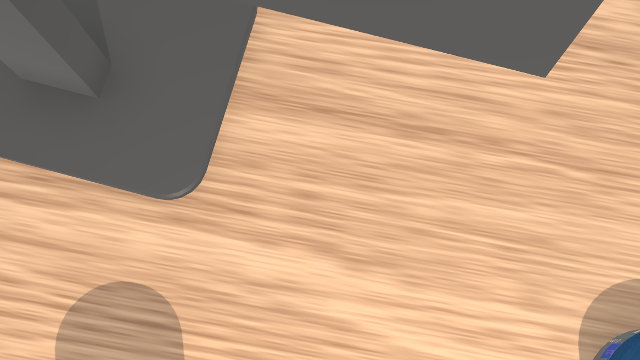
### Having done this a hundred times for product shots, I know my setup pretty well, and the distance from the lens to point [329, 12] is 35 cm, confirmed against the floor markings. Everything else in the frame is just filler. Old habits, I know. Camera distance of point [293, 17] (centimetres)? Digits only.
53.8

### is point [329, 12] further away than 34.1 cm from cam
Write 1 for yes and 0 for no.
1

